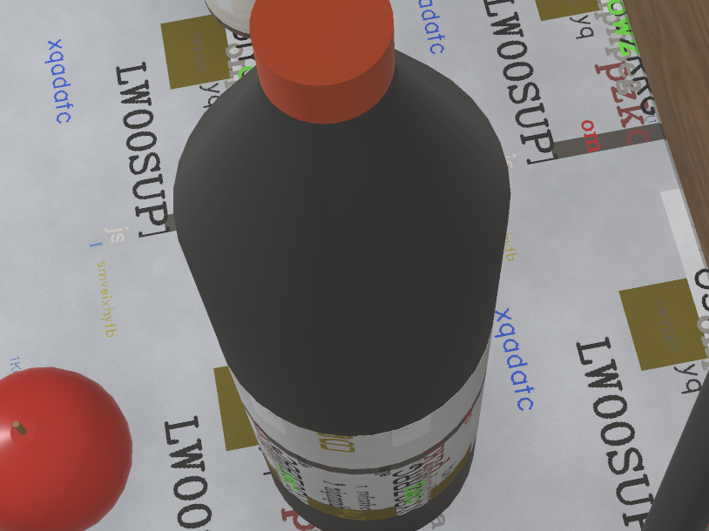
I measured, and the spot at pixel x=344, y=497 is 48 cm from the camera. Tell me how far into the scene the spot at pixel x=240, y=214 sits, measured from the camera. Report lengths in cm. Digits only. 32
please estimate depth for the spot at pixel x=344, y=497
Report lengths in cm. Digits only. 48
